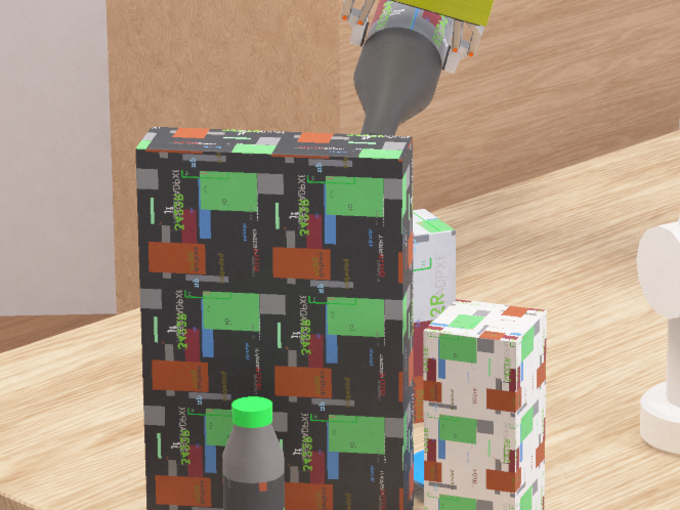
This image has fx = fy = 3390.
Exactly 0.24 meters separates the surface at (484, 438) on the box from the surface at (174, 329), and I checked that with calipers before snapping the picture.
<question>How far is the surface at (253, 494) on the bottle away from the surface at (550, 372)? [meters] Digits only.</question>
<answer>0.46</answer>
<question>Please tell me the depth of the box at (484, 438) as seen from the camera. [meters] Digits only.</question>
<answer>2.32</answer>
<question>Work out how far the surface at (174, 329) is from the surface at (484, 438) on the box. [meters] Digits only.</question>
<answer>0.24</answer>
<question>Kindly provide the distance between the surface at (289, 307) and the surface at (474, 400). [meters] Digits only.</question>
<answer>0.15</answer>
